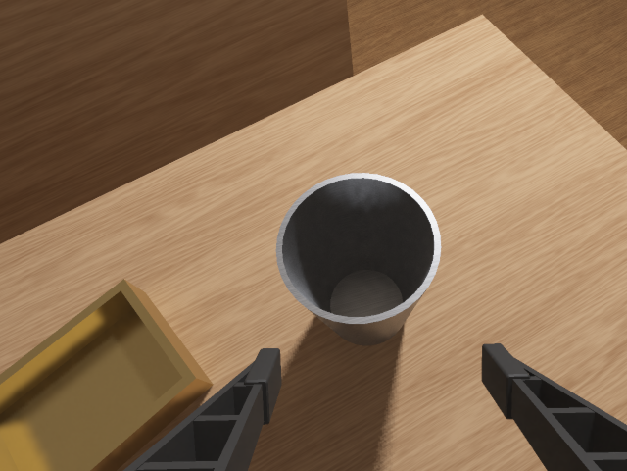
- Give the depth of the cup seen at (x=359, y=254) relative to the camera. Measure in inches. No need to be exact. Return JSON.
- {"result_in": 12}
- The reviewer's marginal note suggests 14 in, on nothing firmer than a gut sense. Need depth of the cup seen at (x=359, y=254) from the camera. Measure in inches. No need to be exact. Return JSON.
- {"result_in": 12}
